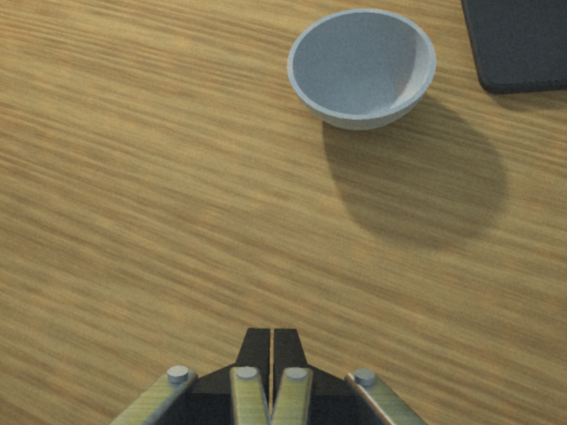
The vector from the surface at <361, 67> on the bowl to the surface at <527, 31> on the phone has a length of 100 millimetres.
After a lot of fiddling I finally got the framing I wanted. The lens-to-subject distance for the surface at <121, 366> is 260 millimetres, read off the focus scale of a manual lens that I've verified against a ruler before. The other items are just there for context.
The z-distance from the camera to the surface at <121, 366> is 260 millimetres.
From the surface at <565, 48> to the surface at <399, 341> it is 195 millimetres.
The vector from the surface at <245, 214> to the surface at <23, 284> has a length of 122 millimetres.
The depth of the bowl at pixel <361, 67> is 325 millimetres.
